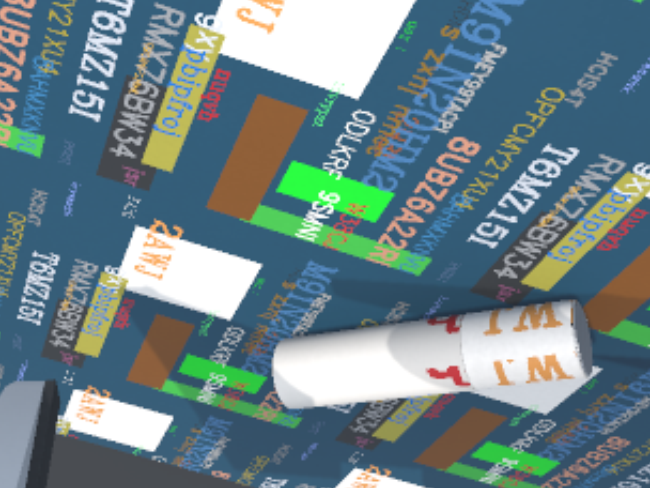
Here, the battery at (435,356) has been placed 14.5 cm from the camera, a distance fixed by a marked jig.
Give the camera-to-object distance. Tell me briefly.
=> Using the given value, 14.5 cm.
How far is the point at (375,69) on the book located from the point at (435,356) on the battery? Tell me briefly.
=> 4.7 cm
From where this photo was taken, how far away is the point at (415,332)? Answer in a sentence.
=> The depth is 14.8 cm.
